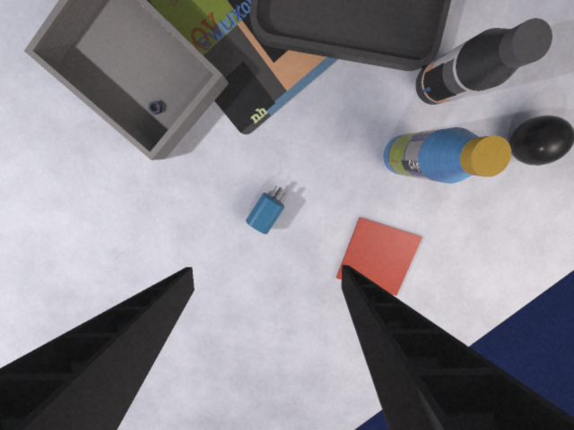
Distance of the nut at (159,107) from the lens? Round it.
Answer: Approx. 32 cm.
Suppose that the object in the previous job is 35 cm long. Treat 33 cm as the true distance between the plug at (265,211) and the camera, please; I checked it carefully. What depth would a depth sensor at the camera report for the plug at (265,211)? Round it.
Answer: 33 cm.
